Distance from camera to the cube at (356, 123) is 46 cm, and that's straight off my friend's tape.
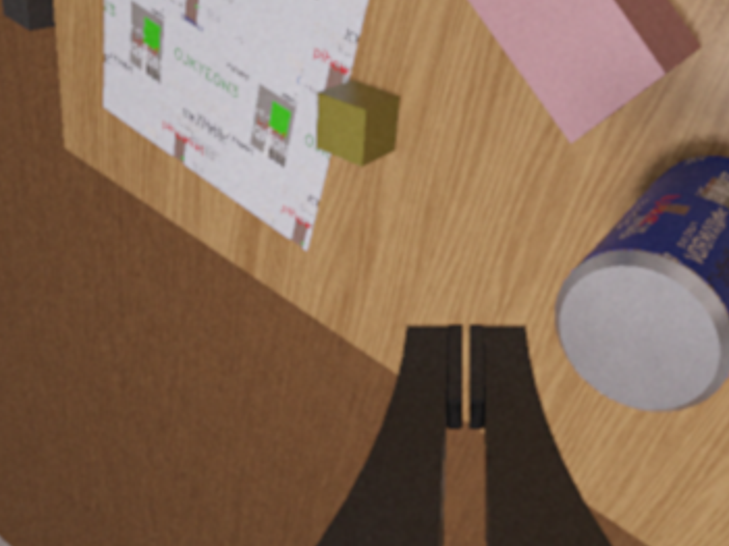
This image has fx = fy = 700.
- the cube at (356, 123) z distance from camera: 46 cm
